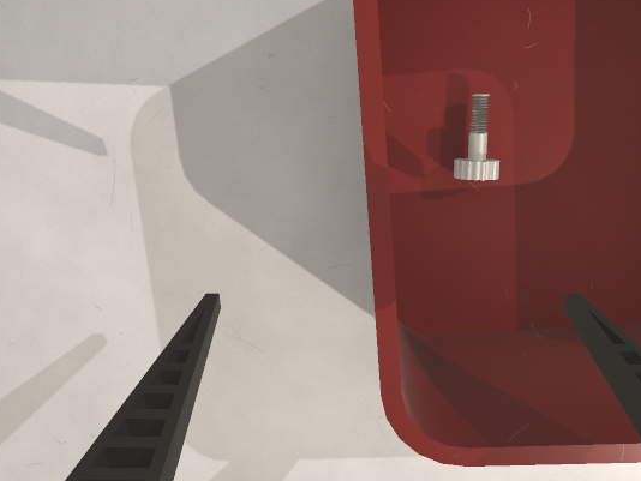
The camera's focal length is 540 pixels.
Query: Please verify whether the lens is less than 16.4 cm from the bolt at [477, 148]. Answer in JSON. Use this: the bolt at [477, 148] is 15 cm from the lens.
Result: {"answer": true}
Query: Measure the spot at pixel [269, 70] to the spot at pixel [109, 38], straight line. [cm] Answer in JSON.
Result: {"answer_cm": 5}
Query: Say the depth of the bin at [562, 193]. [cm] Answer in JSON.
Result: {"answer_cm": 16}
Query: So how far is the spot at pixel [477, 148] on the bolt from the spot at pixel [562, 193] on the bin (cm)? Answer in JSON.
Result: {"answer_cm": 3.2}
